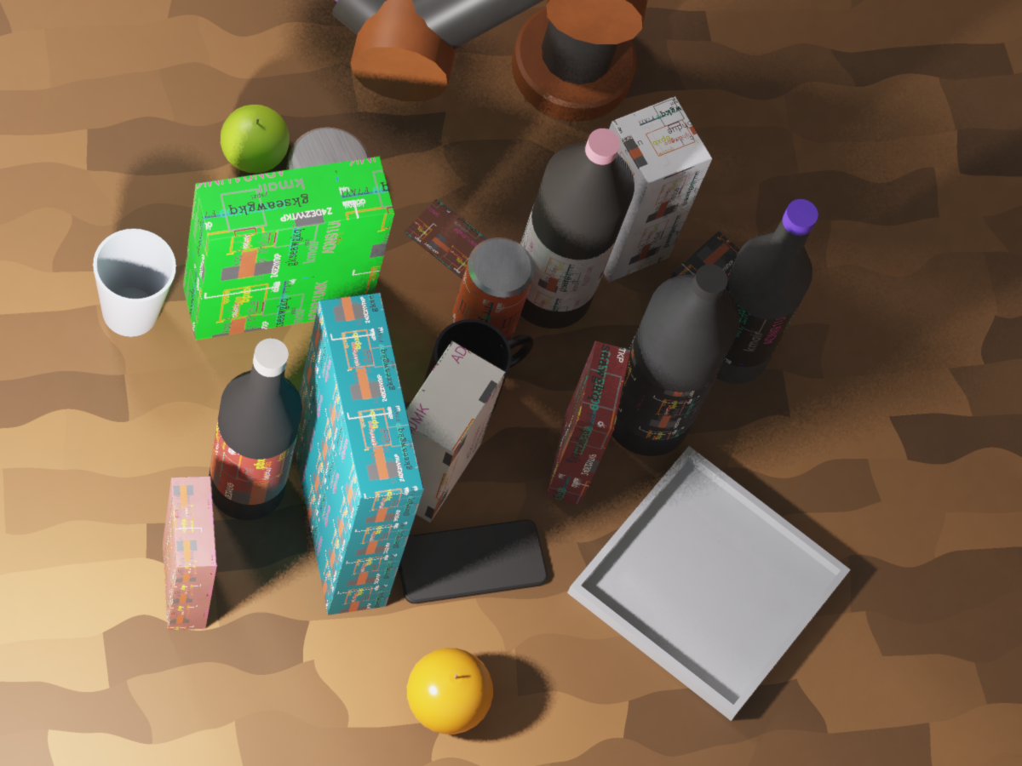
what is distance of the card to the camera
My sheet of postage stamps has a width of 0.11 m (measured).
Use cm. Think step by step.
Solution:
Actual span ≈ 6.6 cm
Endpoints: (420, 215), (470, 254)
Span in the image = √((470 - 420)² + (254 - 215)²) = 63 px
Focal length ≈ 3090 px
Depth = focal length × actual span / span in the image = 3090 × 6.6 / 63 = 323.7 cm
